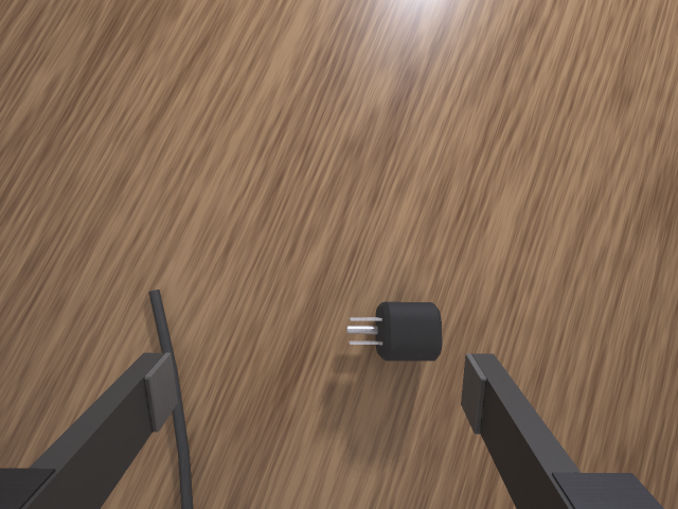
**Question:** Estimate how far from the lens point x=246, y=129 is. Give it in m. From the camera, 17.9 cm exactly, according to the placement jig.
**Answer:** 0.179 metres.

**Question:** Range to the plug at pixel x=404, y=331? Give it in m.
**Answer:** Approx. 0.148 metres.

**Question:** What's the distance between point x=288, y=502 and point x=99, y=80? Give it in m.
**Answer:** Approx. 0.207 metres.

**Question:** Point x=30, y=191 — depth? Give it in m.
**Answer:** Approx. 0.165 metres.

